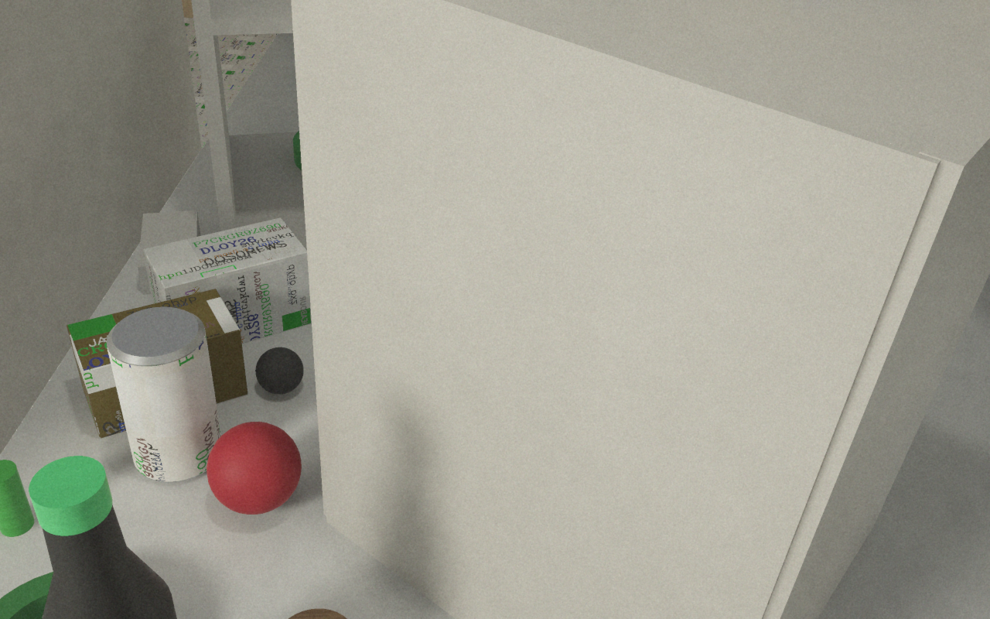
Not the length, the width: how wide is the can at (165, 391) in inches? 2.5 inches wide.
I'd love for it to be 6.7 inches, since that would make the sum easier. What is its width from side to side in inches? Around 2.5 inches across.
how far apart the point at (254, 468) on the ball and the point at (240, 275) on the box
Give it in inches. Around 8.6 inches.
